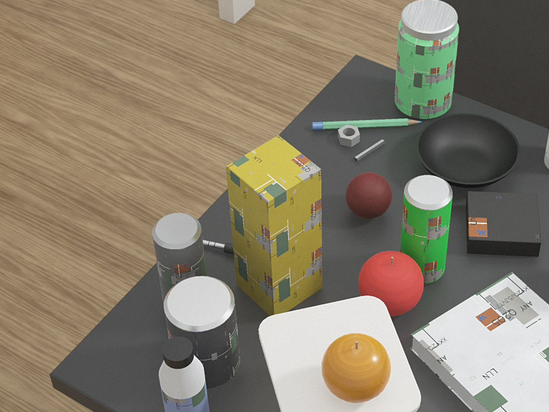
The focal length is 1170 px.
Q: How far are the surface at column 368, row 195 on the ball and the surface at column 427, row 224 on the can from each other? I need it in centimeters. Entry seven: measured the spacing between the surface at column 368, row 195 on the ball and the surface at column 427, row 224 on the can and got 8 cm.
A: 8 cm
